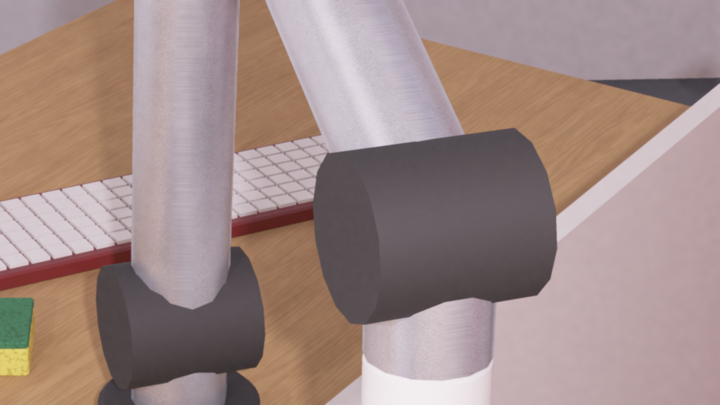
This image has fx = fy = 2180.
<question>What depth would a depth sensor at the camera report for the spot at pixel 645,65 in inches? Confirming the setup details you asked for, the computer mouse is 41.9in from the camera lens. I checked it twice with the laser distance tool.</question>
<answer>183.7in</answer>
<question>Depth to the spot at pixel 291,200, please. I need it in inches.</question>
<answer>73.6in</answer>
